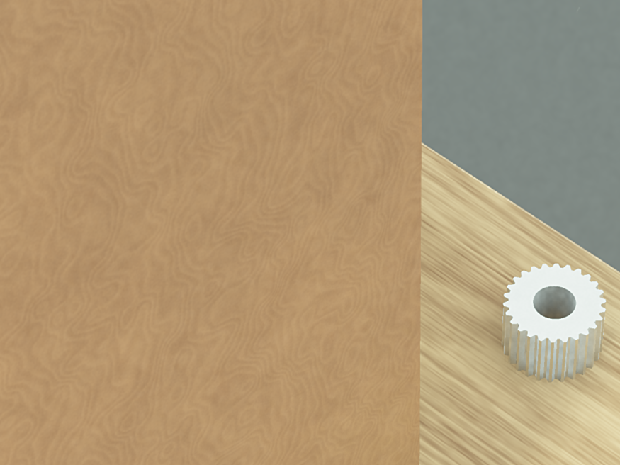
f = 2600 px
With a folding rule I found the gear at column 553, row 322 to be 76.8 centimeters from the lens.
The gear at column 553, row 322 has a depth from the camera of 76.8 centimeters.
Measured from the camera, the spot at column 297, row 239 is 56.9 centimeters away.
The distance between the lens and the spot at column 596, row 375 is 77.9 centimeters.
